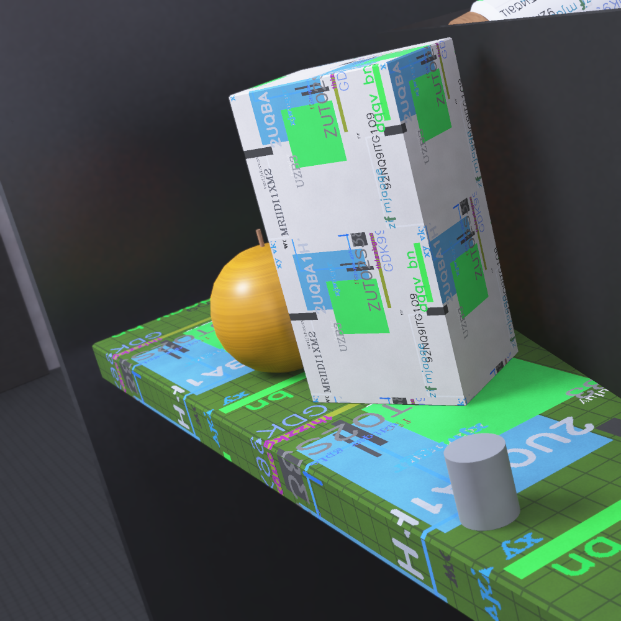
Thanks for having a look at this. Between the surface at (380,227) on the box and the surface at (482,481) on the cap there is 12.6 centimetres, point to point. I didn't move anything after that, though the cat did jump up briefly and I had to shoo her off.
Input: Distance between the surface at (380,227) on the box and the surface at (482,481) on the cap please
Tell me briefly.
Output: No need to estimate: it's 12.6 centimetres.
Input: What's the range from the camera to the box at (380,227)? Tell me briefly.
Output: It's 40.5 centimetres away.
